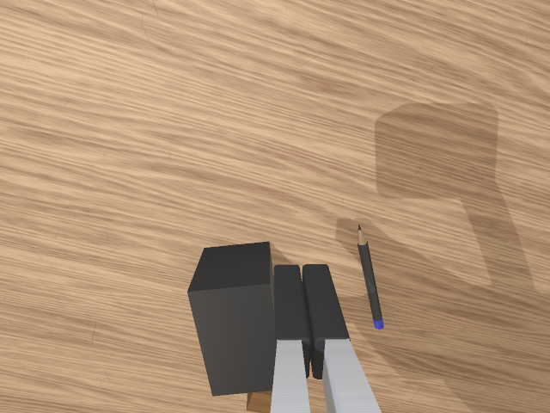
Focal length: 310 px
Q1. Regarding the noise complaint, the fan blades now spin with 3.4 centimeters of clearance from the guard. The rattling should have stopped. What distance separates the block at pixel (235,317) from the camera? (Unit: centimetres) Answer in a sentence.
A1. That's 20.2 centimeters.

